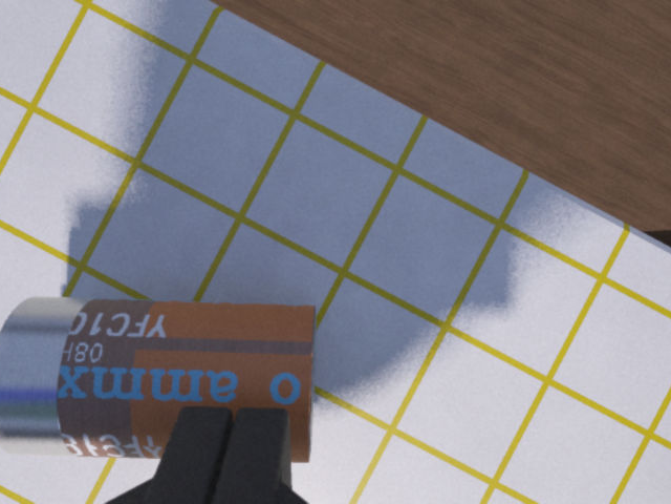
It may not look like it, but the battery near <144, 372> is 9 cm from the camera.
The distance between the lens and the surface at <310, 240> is 11.7 cm.
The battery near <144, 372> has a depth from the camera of 9 cm.
